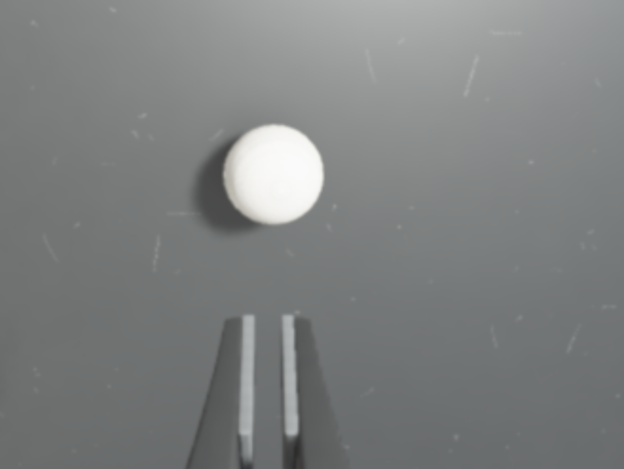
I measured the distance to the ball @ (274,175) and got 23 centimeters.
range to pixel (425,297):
32.1 centimeters
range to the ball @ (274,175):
23 centimeters
